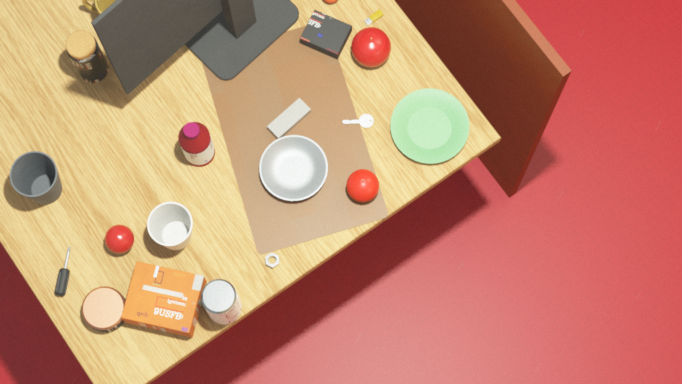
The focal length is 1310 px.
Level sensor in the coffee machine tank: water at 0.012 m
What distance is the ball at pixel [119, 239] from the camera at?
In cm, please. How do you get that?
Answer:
True span ≈ 5.6 cm
Opposite edges: (104, 239), (134, 239)
Apparent span = 134 − 104 = 30 px
Distance = focal length × true span ÷ apparent span = 1310 × 5.6 ÷ 30 = 244.5 cm
